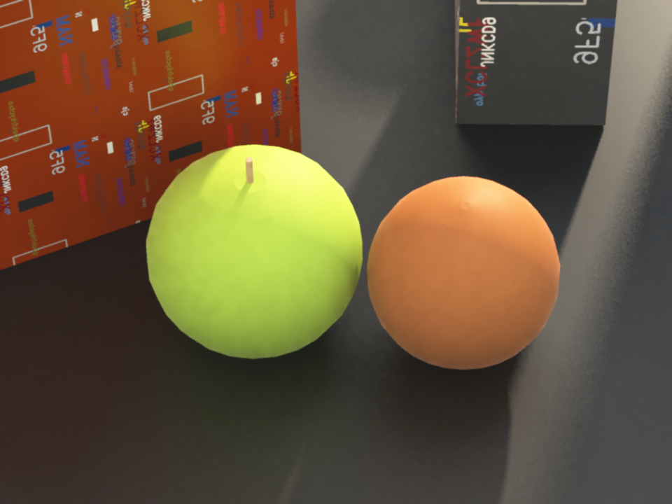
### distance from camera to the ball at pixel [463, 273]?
The ball at pixel [463, 273] has a depth from the camera of 74.5 cm.

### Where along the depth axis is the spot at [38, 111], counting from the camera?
The depth of the spot at [38, 111] is 78.3 cm.

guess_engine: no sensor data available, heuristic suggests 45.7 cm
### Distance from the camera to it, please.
The camera is separated from the spot at [38, 111] by 78.3 cm.

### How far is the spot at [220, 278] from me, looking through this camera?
The camera depth at the spot at [220, 278] is 75.1 cm.

